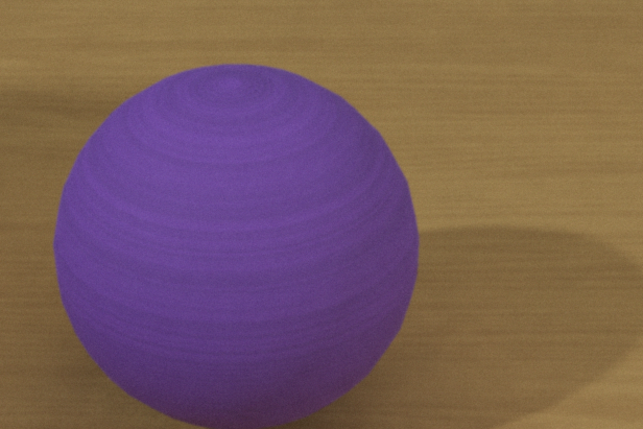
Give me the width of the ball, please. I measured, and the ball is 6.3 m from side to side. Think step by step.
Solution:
6.3 m can't be right, so I'll go by the picture.
Distance from the camera: about 25.7 cm
Edge pixels: (79, 338), (392, 156)
Size in pixels = sqrt((392 - 79)^2 + (338 - 156)^2) = 362 px
Focal length: about 1470 px
Actual size = distance from the camera * size in pixels / focal length = 25.7 * 362 / 1470 = 6.3 cm
